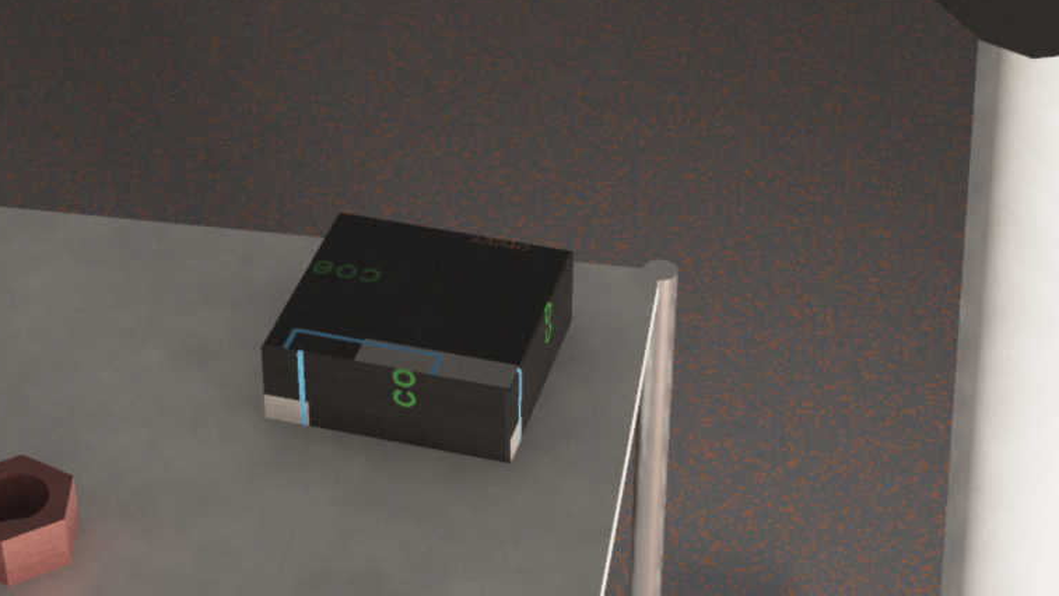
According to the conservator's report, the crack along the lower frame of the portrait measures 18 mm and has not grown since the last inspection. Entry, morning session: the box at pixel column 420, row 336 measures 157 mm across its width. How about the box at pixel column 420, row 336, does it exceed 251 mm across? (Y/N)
N

